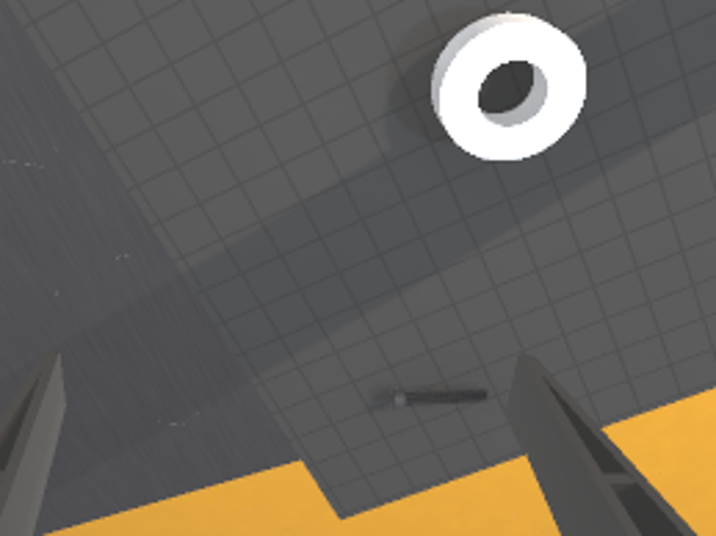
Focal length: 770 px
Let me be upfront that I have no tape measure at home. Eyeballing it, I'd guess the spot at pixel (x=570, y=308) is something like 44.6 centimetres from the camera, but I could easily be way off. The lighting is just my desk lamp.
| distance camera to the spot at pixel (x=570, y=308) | 45.6 centimetres |
